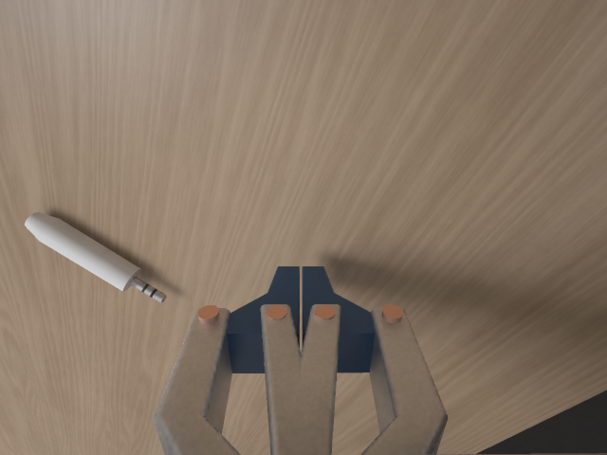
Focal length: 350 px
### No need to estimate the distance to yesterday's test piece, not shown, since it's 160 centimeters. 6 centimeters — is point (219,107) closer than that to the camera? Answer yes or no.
No

